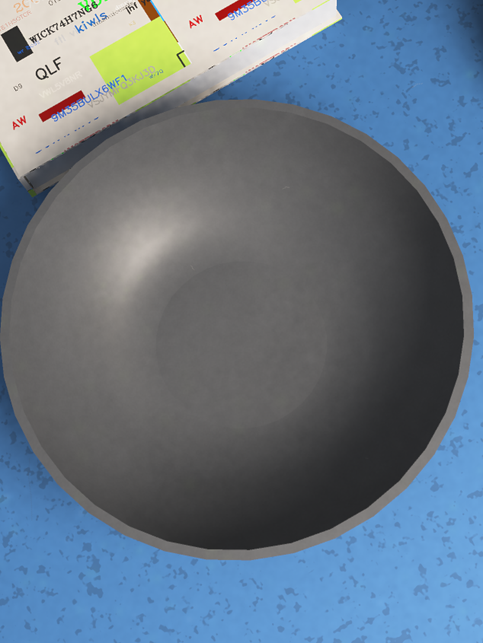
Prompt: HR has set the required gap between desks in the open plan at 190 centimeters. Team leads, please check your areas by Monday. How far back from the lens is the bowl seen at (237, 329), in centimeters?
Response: 34.5 cm

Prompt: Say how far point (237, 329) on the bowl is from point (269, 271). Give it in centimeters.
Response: 2.4 cm

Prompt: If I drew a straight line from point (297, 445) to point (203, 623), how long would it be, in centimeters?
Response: 6.7 cm

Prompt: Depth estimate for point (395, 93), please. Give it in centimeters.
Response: 36.7 cm

